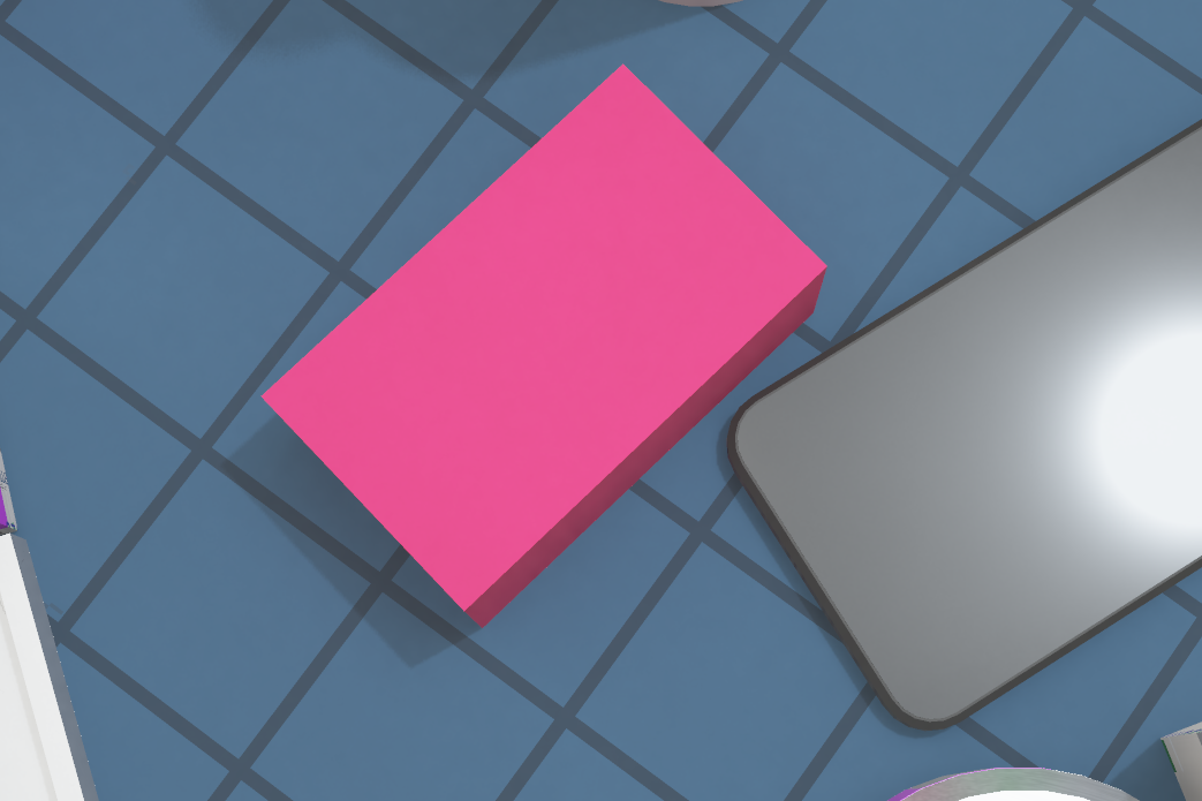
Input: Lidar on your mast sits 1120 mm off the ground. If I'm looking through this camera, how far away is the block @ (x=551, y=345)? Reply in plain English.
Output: The depth is 400 mm.
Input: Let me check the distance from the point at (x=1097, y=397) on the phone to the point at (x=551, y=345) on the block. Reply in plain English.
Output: ~110 mm
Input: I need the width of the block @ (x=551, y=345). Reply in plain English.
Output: Close to 61 mm.
